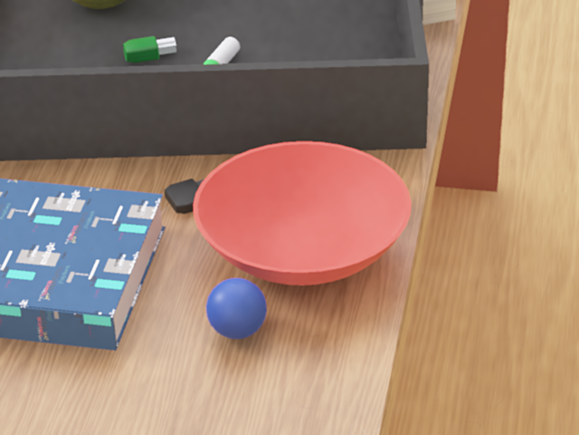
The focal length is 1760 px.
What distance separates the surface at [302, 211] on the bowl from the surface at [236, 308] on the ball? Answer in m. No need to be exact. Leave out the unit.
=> 0.15
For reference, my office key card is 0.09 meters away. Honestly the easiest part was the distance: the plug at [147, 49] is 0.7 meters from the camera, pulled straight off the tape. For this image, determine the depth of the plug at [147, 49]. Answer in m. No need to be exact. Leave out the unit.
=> 0.7
